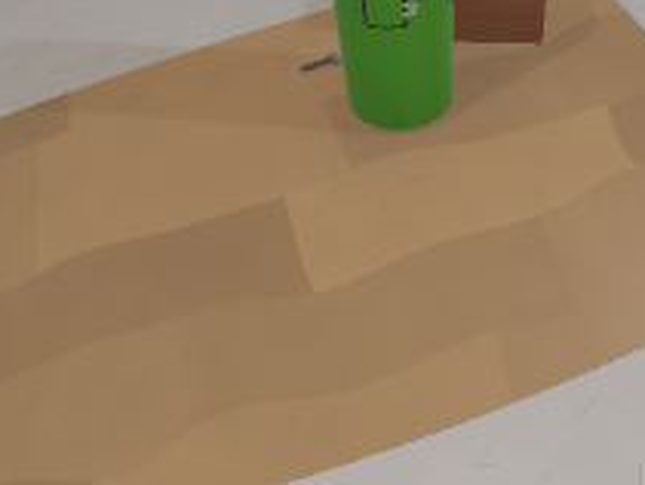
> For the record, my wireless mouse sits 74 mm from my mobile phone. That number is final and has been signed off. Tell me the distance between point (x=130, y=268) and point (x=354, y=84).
About 133 mm
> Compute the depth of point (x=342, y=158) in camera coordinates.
About 335 mm
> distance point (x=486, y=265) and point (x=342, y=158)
About 89 mm
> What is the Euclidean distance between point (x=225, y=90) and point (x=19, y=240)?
About 135 mm
